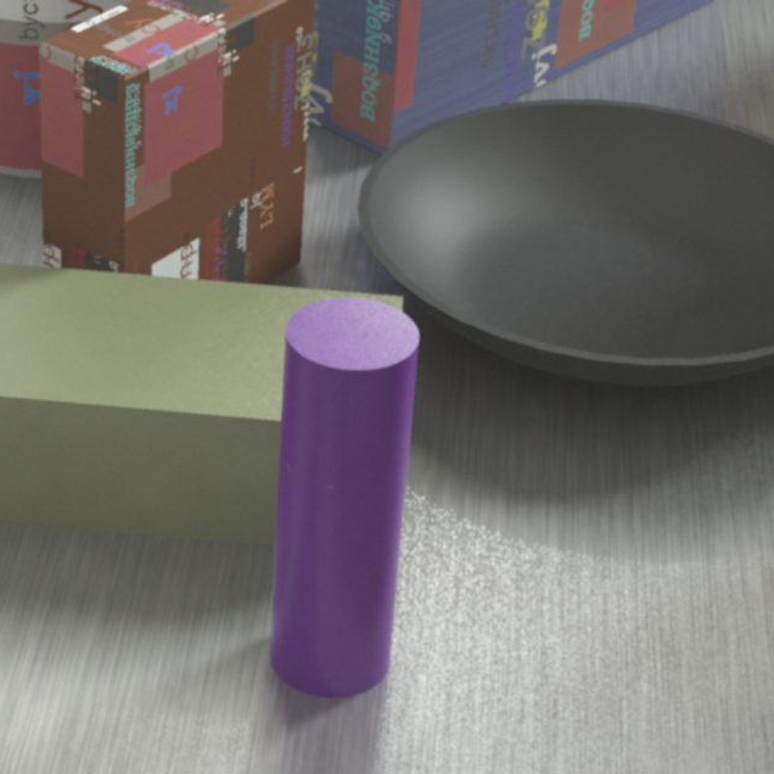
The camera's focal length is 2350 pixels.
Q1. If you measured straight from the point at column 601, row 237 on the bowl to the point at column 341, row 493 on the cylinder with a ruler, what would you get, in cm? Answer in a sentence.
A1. It comes to 21.6 centimetres.

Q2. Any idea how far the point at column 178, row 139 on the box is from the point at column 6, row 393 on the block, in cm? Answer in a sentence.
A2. It comes to 9 centimetres.

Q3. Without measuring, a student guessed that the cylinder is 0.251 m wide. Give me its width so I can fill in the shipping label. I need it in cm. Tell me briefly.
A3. About 2.6 centimetres.

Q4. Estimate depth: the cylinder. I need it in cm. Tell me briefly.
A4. Maybe 47.7 centimetres.

